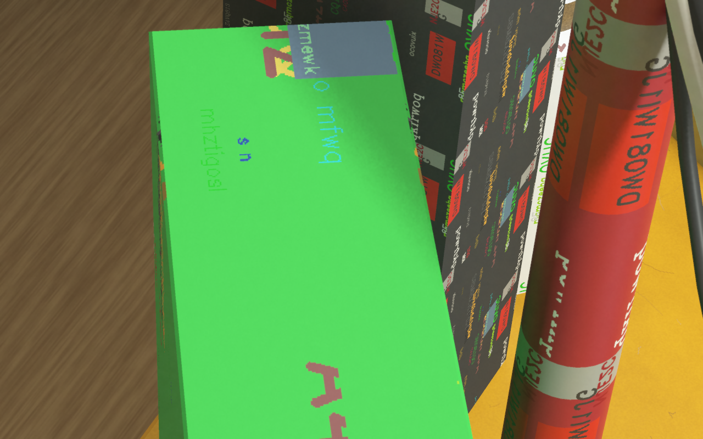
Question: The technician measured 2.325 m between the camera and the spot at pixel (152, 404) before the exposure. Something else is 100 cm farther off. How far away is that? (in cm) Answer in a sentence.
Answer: That comes to 332.5 cm.

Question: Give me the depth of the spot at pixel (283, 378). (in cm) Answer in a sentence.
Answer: It's 59.4 cm away.

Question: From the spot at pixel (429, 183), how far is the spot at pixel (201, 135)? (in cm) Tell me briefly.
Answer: 11.8 cm

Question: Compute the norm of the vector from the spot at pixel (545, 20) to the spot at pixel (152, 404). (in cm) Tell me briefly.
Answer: 161.2 cm

